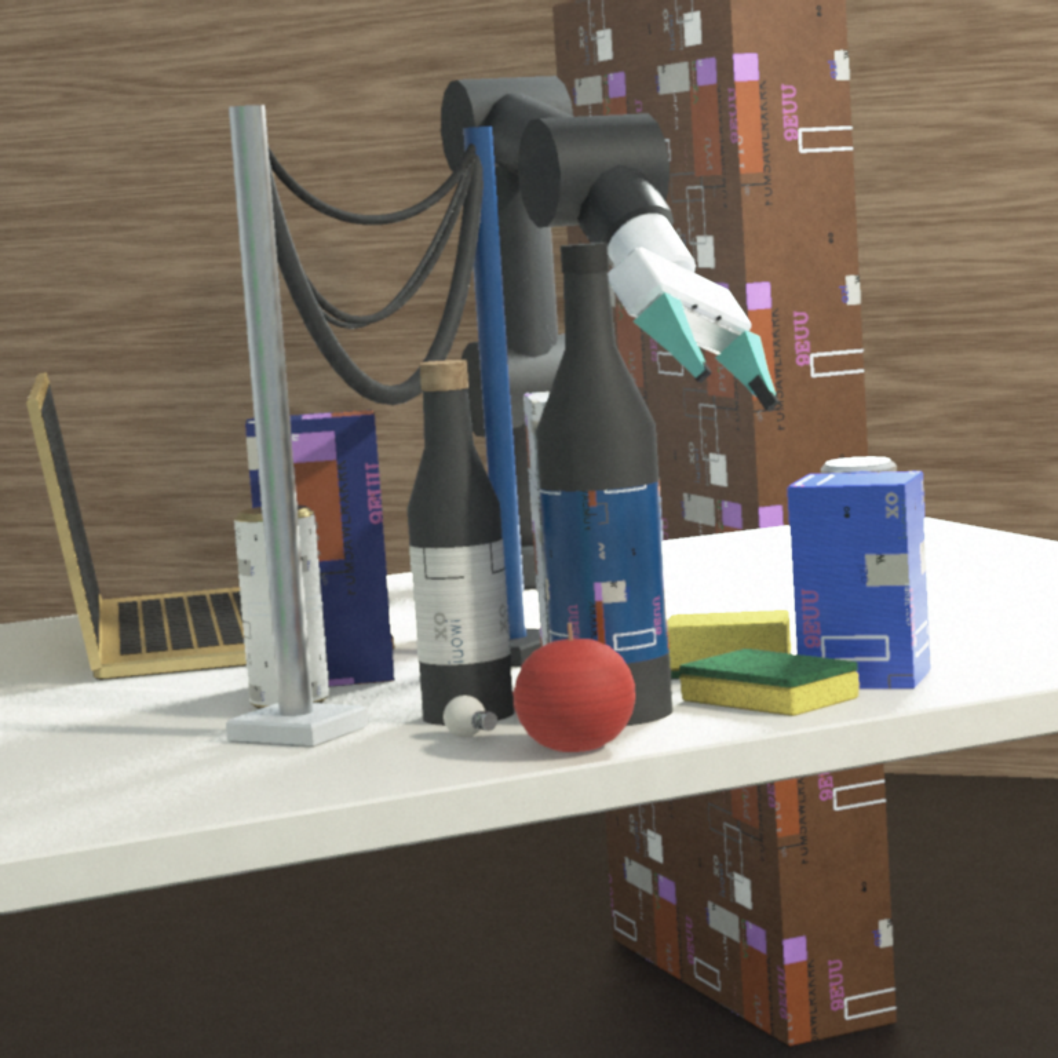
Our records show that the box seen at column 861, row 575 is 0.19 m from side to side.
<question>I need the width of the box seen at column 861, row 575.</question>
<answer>0.19 m.</answer>
